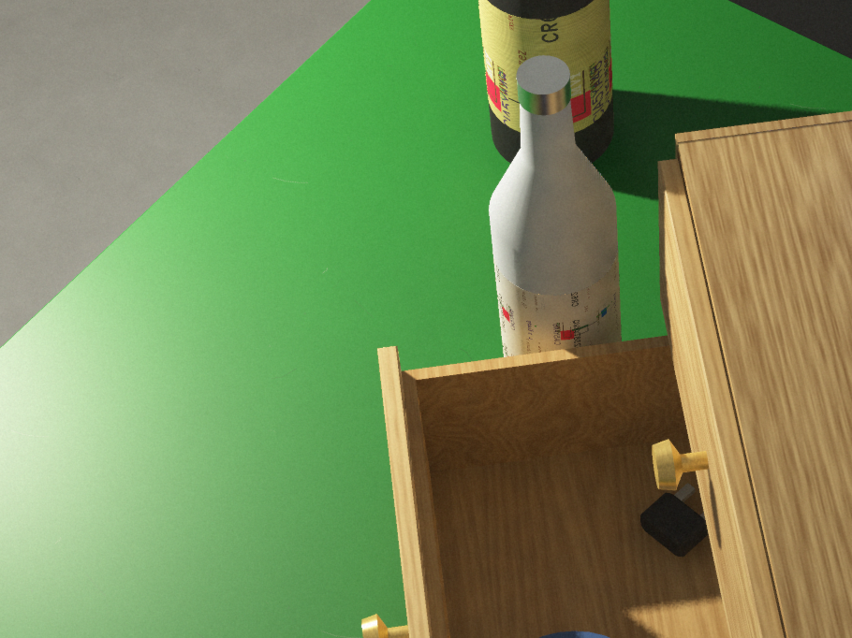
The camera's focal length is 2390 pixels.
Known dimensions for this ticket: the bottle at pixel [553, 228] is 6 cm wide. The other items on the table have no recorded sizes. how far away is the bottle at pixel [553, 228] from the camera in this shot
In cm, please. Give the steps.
Actual size: about 6.0 cm, as given
Opposite edges: (488, 209), (614, 197)
Apparent size = sqrt((614 - 488)^2 + (209 - 197)^2) = 127 px
Depth = focal length * actual size / apparent size = 2390 * 6.0 / 127 = 112.9 cm
